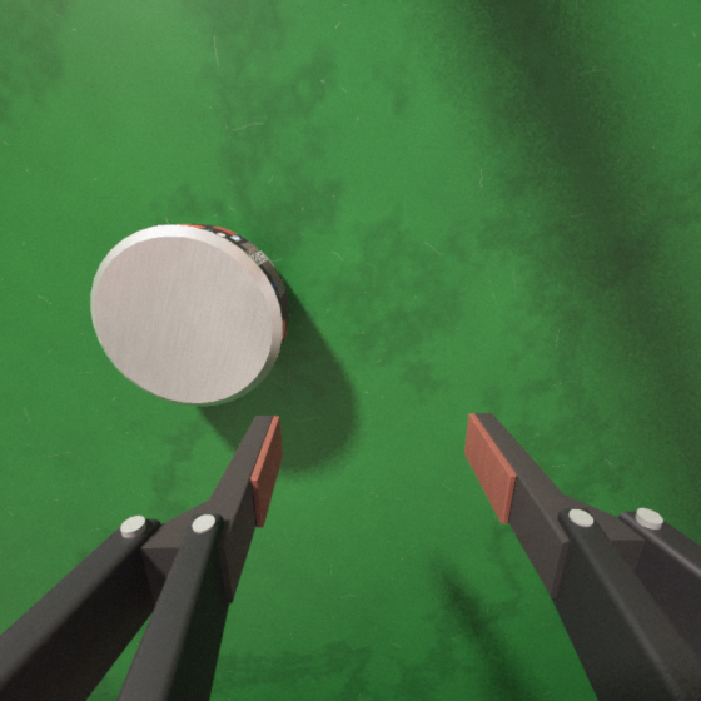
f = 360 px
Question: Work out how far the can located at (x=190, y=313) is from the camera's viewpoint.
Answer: 0.16 m

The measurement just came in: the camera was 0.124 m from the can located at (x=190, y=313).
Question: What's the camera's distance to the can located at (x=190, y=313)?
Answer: 0.124 m

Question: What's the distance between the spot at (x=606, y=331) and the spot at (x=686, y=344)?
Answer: 0.039 m

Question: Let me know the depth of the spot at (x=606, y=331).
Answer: 0.16 m

